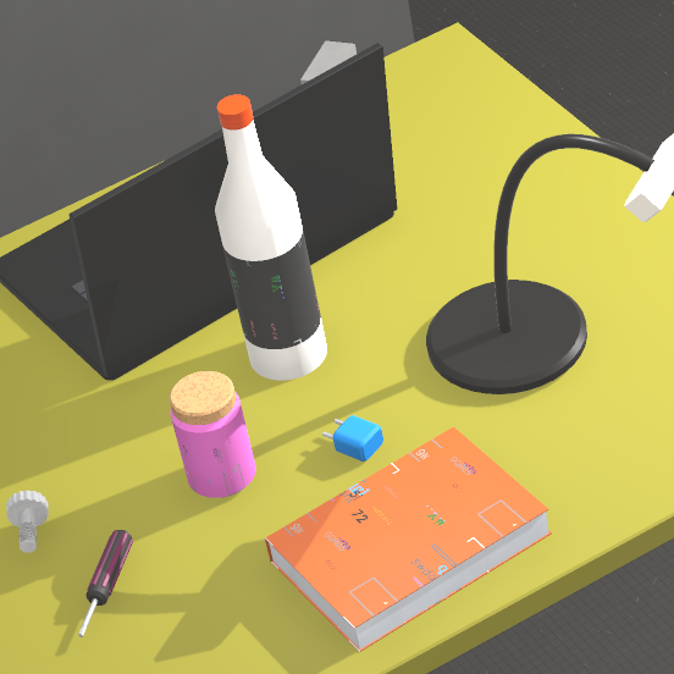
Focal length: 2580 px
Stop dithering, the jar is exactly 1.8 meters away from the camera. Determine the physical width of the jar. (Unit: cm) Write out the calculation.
Depth = 180.0 cm (given)
Edge pixels: (177, 442), (244, 426)
Apparent size = √((244 − 177)² + (442 − 426)²) = 69 px
Actual size = depth × apparent size / focal length = 180.0 × 69 / 2580 = 4.8 cm
